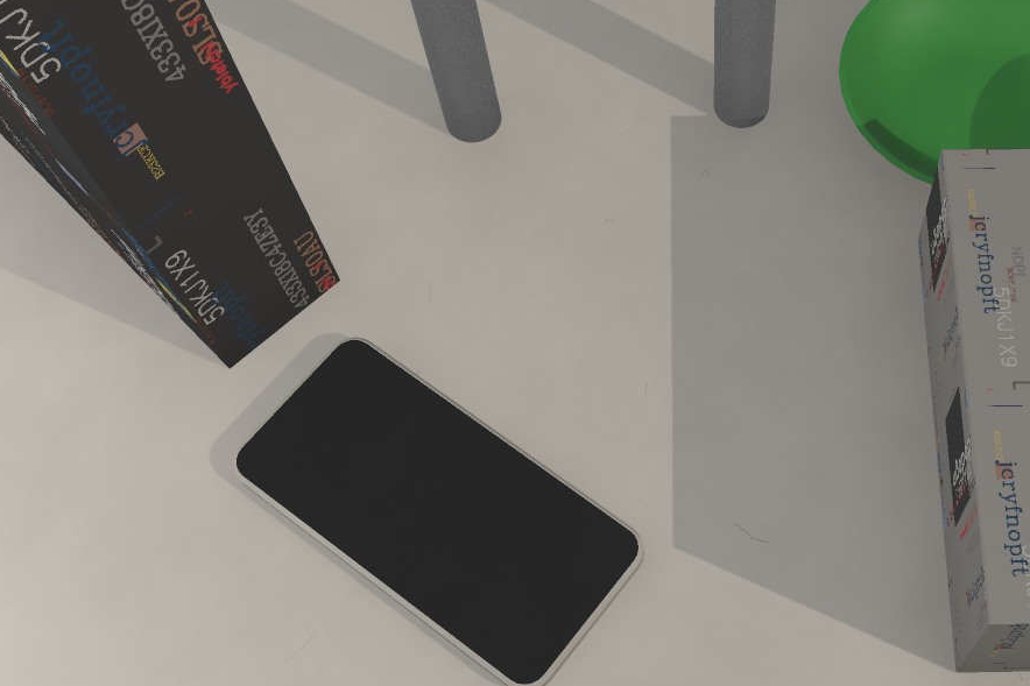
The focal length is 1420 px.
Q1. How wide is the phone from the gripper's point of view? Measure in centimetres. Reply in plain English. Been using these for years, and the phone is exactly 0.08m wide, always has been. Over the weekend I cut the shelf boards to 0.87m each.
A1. 8 cm

